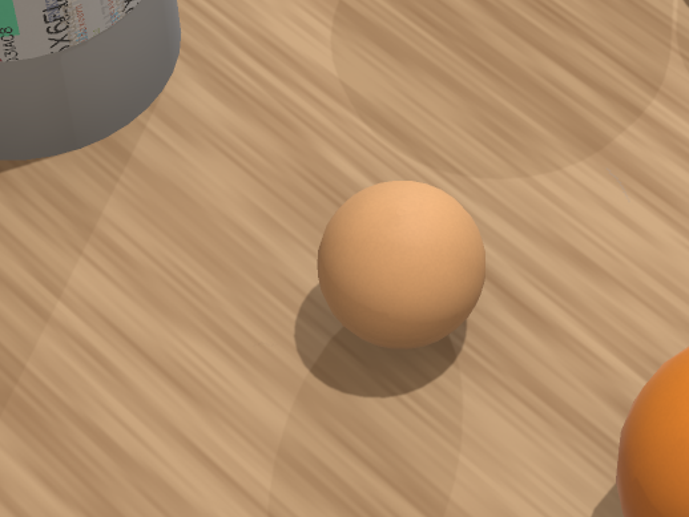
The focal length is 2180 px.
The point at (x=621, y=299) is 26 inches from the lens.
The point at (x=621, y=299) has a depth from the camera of 26 inches.
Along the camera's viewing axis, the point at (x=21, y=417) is 25.2 inches out.
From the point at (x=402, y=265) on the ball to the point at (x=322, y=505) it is 2.8 inches.
